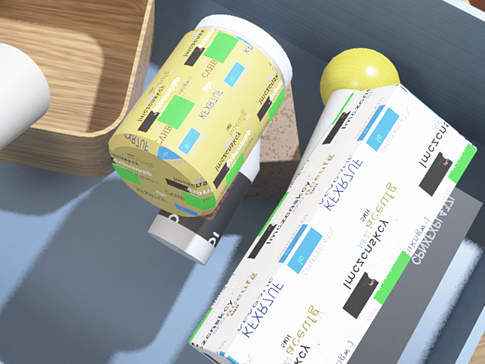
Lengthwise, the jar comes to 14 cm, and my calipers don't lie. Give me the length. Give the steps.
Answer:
True span ≈ 14.0 cm (as stated)
No estimate is needed, so the answer is 14.0 cm.
